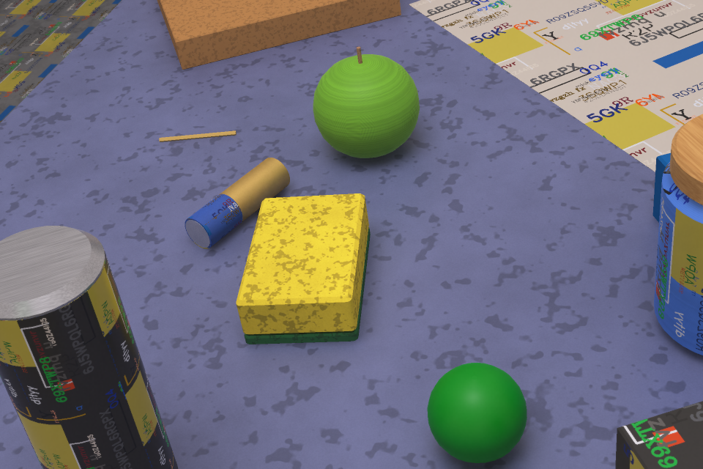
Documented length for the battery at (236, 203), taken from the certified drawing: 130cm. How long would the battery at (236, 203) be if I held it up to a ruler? 130cm can't be right. It looks like about 7.3cm.
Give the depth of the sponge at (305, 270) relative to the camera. The depth is 53.8cm.
